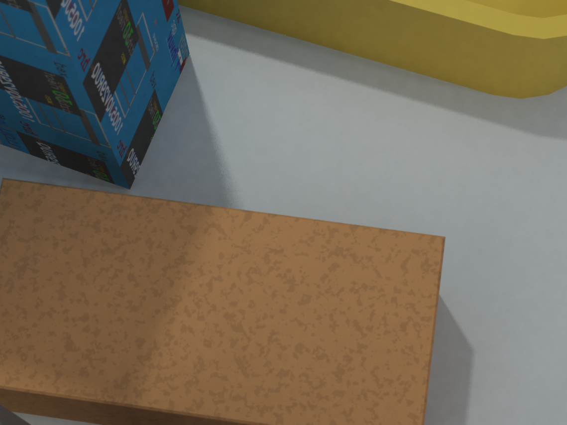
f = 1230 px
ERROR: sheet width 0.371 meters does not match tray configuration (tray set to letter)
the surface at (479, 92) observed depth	0.466 meters.
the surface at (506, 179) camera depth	0.455 meters.
